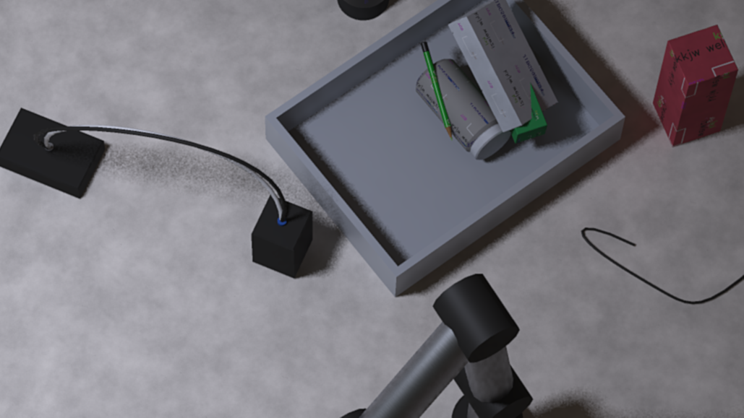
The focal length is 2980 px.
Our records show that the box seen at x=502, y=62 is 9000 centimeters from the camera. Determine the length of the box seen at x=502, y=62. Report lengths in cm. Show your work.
9000 centimeters can't be right, so I'll go by the picture.
Distance from the camera ≈ 411.3 cm
Opposite edges: (475, 9), (531, 118)
Apparent size = √((531 - 475)² + (118 - 9)²) = 123 px
Real size = distance from the camera × apparent size / focal length = 411.3 × 123 / 2980 = 17.0 cm
